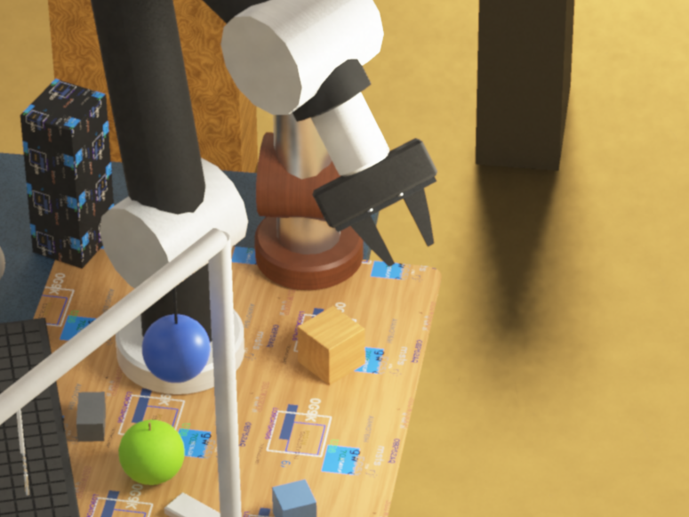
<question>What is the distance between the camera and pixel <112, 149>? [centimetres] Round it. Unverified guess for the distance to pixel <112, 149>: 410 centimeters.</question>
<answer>About 492 centimeters from the camera.</answer>
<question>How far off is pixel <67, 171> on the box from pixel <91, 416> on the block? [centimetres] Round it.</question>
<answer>They're about 31 centimeters apart.</answer>
